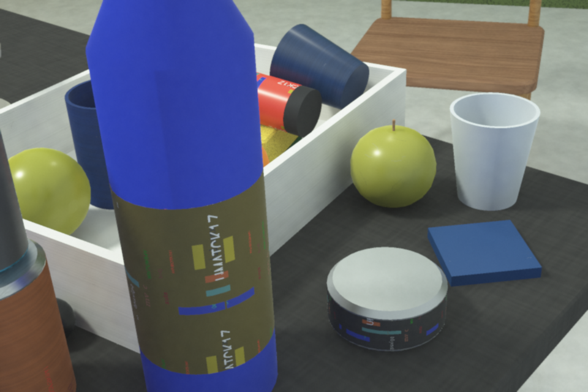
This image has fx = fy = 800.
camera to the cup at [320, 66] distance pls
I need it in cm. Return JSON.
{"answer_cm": 76}
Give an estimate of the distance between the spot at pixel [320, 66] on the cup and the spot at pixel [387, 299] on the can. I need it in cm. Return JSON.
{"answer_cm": 29.6}
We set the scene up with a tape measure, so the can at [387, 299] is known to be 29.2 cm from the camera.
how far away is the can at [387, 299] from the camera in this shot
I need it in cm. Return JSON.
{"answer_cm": 29.2}
